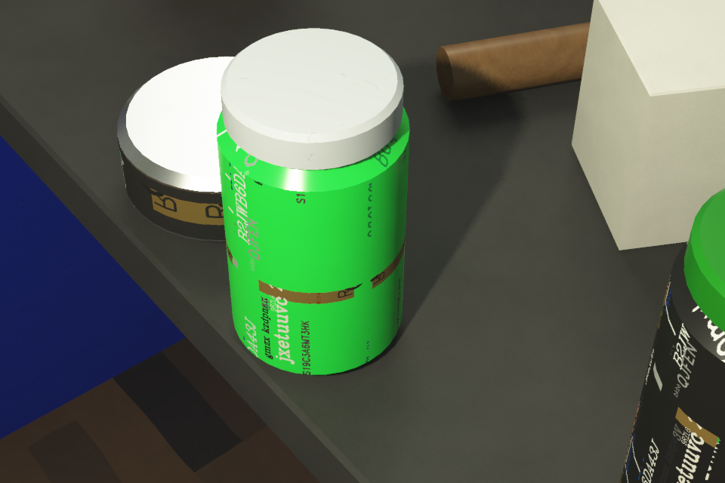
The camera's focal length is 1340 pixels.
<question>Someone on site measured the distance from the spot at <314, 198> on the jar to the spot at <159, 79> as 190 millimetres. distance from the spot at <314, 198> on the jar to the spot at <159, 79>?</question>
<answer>190 millimetres.</answer>
